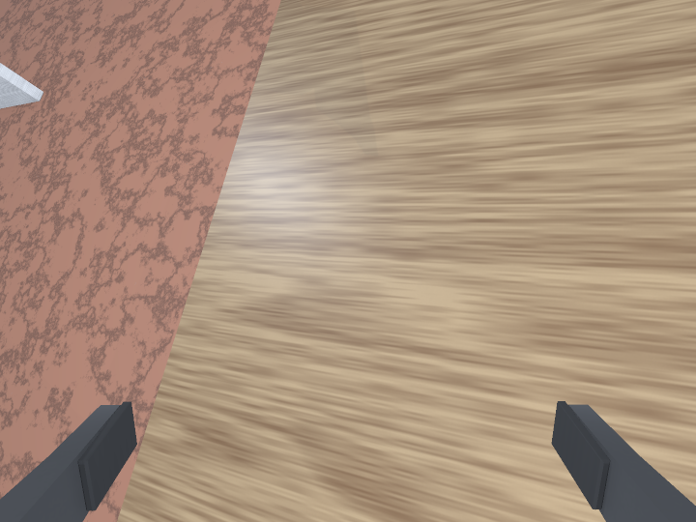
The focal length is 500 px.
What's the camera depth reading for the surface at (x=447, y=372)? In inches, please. 9.1 inches
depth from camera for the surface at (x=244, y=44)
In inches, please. 61.4 inches
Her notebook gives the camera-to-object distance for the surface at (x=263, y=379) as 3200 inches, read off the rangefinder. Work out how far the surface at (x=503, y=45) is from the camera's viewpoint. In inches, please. 11.1 inches
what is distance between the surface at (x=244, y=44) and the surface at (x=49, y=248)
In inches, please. 36.1 inches
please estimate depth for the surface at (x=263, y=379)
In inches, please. About 10.8 inches, going by the photo. Is 3200 inches a typo?
